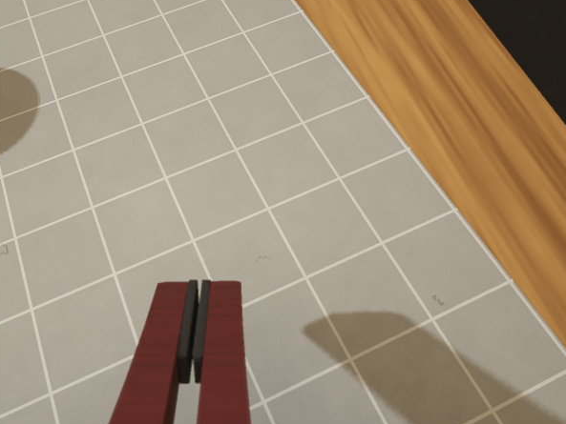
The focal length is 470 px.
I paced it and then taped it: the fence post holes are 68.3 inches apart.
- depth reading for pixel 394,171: 5.9 inches
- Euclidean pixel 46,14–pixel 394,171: 6 inches
